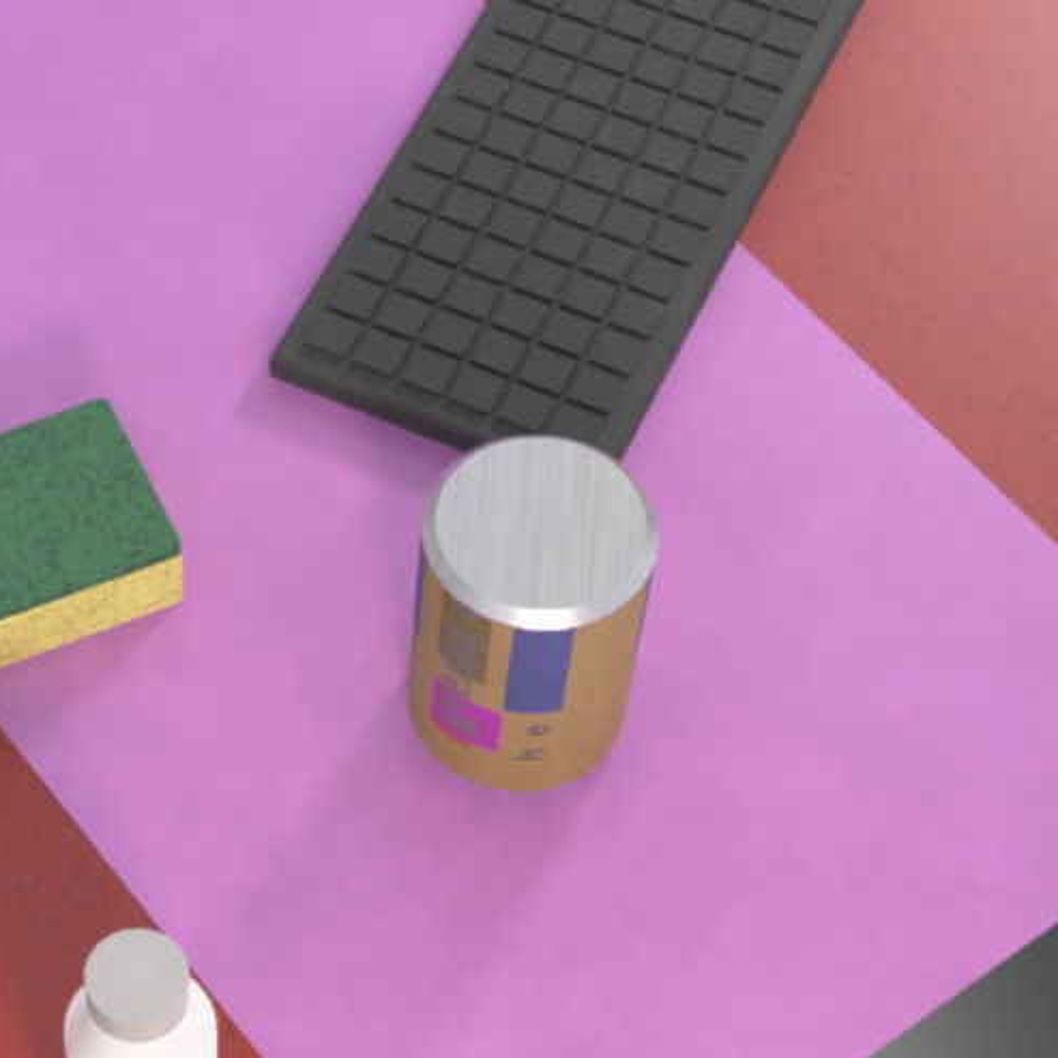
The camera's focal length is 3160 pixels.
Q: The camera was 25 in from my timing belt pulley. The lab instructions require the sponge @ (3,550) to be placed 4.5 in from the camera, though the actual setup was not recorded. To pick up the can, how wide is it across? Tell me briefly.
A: Just about 2.8 in.
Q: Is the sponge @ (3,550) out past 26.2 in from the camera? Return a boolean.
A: true
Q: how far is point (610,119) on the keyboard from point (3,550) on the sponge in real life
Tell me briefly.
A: Around 12 in, point to point.
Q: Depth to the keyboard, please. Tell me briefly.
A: 47.2 in or so.
